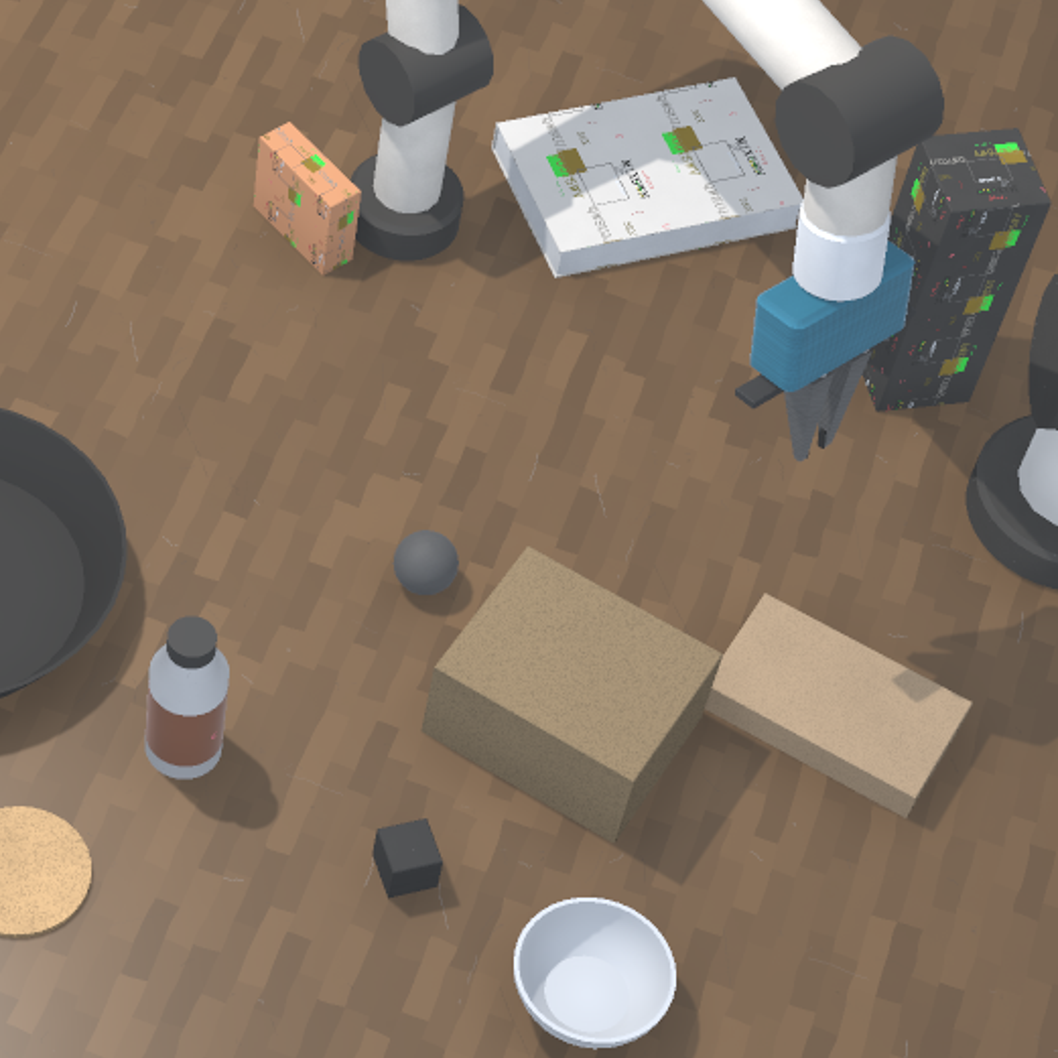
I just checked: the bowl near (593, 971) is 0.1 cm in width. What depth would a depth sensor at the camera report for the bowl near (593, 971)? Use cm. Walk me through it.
0.1 cm can't be right, so I'll go by the picture.
Actual span ~ 9.6 cm
Edge pixels: (514, 972), (675, 972)
Span in pixels = 675 - 514 = 161 px
Focal length ~ 2940 px
Distance = focal length * actual span / span in pixels = 2940 * 9.6 / 161 = 175.3 cm
